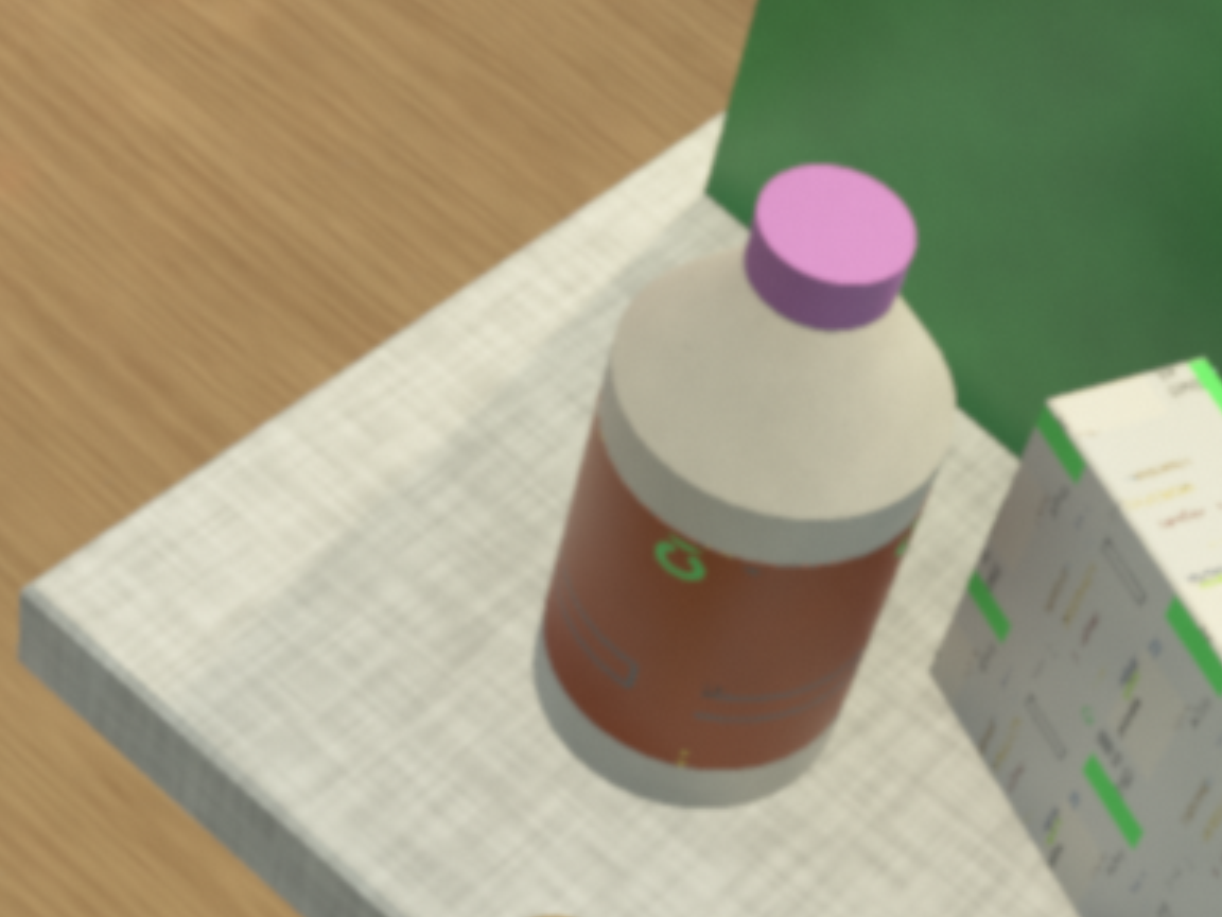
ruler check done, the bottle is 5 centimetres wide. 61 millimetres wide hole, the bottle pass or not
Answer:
yes
